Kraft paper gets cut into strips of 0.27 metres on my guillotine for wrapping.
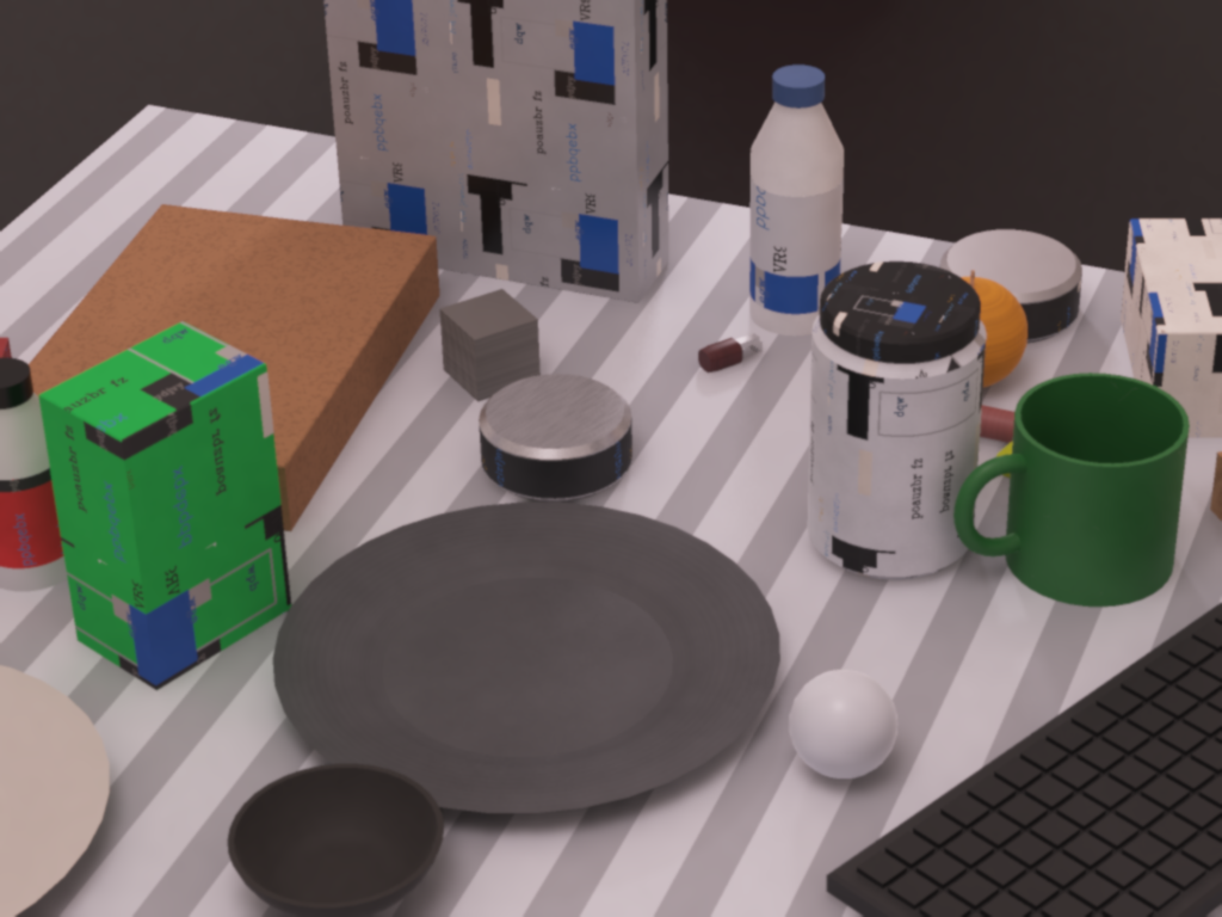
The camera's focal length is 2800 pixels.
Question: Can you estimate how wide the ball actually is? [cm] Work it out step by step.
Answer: Distance ~ 132.2 cm
Opposite edges: (790, 724), (896, 724)
Size in the image = 896 - 790 = 106 px
Actual size = distance * size in the image / focal length = 132.2 * 106 / 2800 = 5.0 cm
